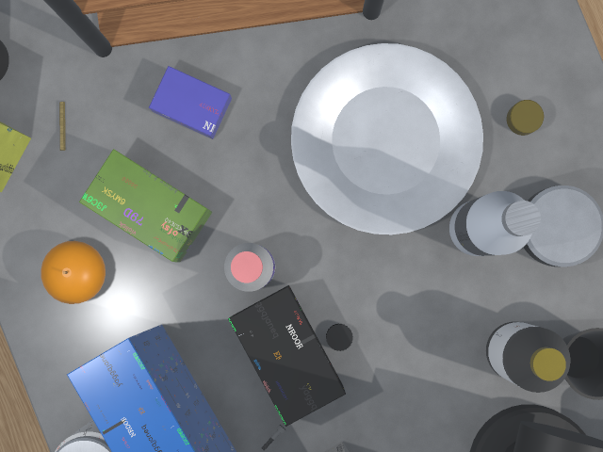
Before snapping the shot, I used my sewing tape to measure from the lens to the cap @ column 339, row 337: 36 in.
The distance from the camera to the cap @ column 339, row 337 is 36 in.
